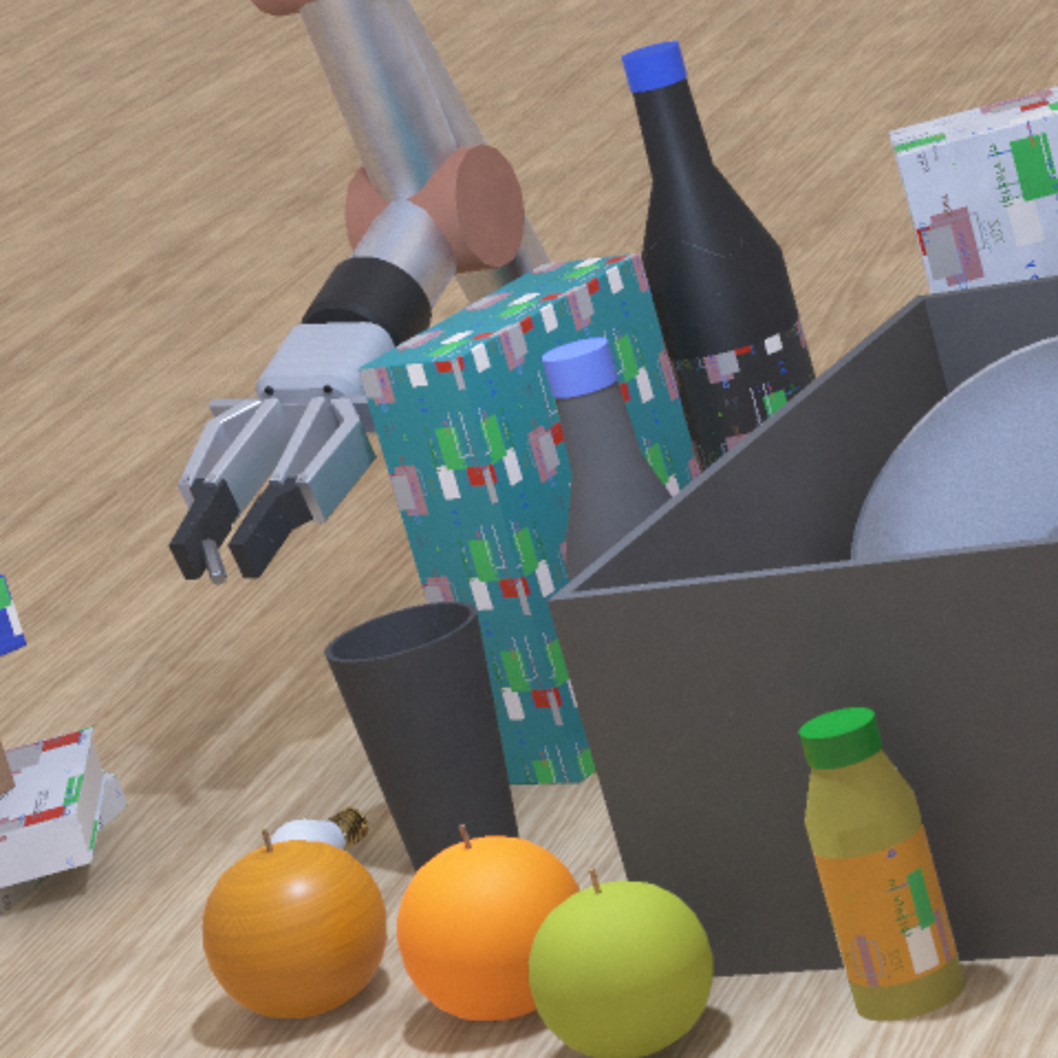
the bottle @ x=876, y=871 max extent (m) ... 0.12
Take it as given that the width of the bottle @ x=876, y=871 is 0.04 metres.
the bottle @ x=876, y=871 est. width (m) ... 0.04
